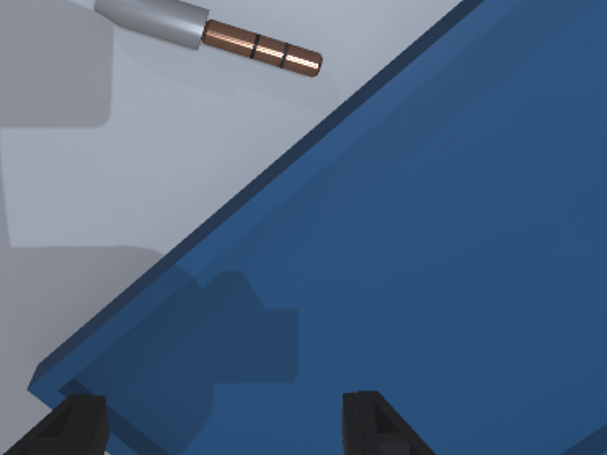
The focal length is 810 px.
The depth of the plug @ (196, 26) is 18.8 cm.
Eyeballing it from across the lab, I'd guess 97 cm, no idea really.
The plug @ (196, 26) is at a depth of 18.8 cm.
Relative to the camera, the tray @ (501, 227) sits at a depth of 22.3 cm.
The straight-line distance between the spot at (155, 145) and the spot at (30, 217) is 4.1 cm.
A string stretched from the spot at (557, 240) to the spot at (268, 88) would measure 9.1 cm.
